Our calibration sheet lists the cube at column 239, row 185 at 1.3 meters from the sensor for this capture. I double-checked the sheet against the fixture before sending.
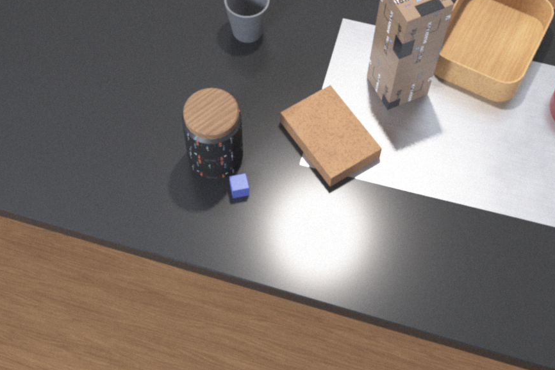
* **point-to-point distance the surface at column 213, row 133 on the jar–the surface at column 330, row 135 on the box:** 0.2 meters
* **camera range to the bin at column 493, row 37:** 1.45 meters
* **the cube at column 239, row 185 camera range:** 1.3 meters
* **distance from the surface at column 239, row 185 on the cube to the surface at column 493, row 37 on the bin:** 0.5 meters
